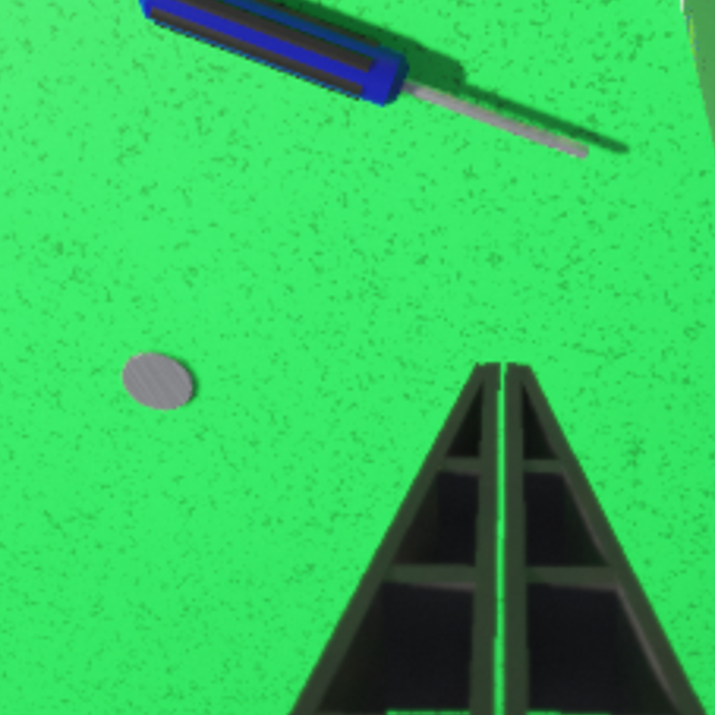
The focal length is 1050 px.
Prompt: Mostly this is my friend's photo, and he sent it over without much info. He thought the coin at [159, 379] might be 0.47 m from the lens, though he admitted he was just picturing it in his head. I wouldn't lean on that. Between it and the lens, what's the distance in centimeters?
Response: 37.4 cm

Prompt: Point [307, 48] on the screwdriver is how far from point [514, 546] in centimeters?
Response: 18.7 cm

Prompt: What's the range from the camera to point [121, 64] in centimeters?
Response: 30.5 cm

